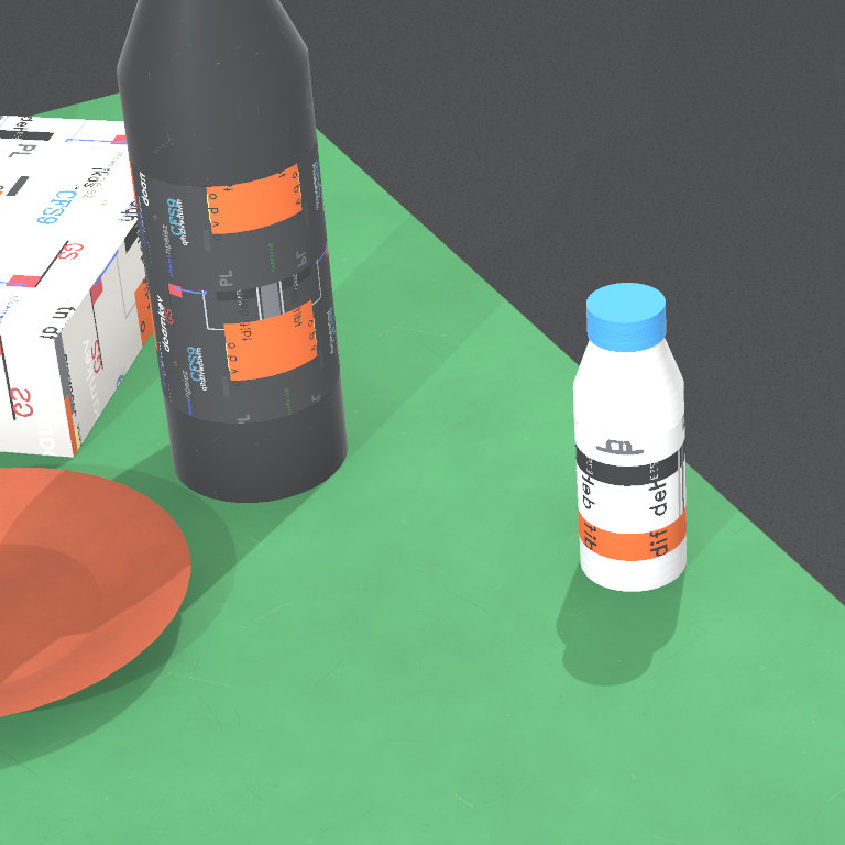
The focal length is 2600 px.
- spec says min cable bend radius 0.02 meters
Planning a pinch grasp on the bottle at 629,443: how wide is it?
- 0.04 meters
